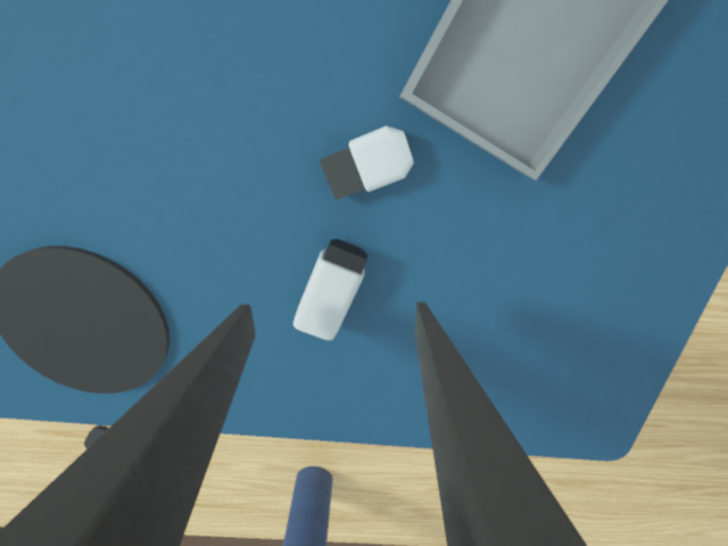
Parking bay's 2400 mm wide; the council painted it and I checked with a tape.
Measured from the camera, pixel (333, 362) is 229 mm away.
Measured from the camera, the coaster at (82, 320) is 214 mm away.
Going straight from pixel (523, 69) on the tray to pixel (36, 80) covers 214 mm.
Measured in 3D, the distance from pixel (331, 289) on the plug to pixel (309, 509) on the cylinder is 150 mm.
